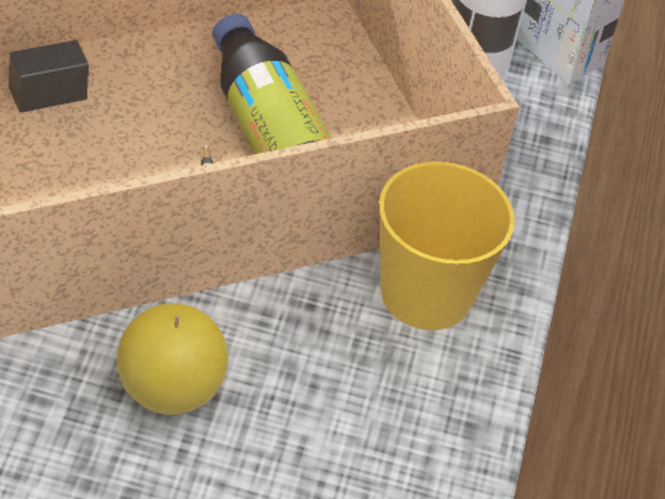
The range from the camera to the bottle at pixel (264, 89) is 1.4 metres.
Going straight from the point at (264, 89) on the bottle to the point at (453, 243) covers 0.18 metres.
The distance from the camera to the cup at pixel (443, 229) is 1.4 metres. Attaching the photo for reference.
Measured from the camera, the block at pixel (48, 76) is 1.45 metres away.
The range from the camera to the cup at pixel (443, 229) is 1.4 metres.
